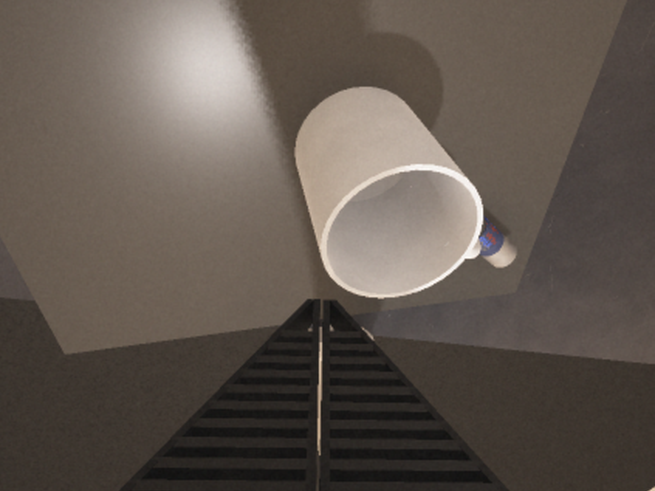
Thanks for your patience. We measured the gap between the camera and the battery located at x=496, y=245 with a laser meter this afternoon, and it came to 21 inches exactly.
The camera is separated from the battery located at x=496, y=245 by 21 inches.
